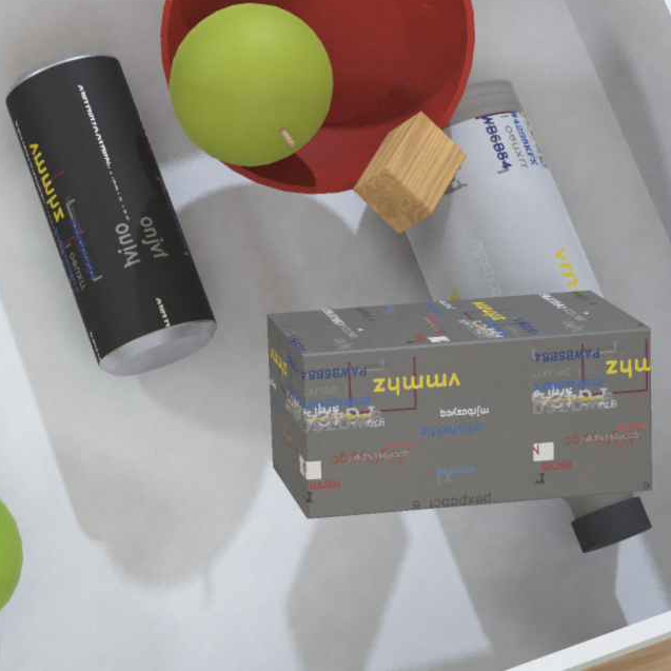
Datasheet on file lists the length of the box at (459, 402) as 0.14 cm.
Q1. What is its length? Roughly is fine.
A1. That 0.14 cm doesn't fit this picture. I'd estimate 0.14 m.

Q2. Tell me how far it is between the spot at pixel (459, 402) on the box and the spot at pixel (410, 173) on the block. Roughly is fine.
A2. 0.1 m

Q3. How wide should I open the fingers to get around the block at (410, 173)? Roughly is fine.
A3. 0.04 m

